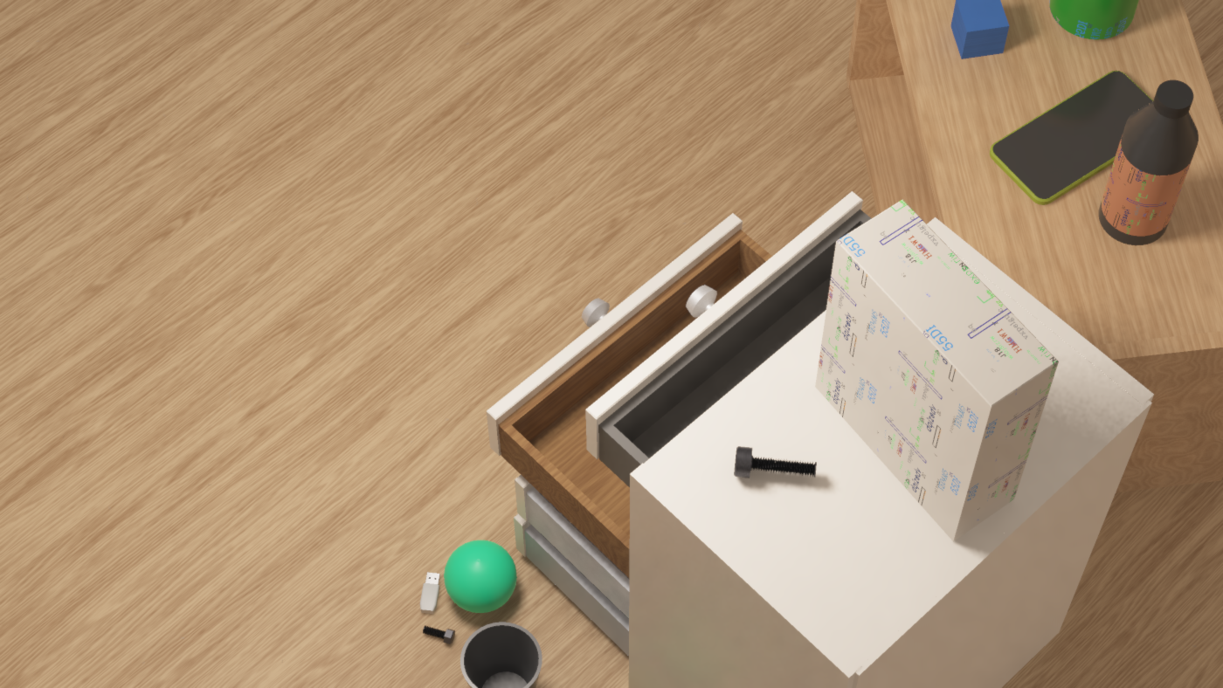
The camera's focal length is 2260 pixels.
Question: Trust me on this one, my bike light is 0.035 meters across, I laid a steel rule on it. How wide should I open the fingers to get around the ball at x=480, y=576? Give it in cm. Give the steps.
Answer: Depth: about 204.8 cm
Edges: (444, 576), (516, 576)
Size in pixels = 516 - 444 = 72 px
Real size = depth * size in pixels / focal length = 204.8 * 72 / 2260 = 6.5 cm
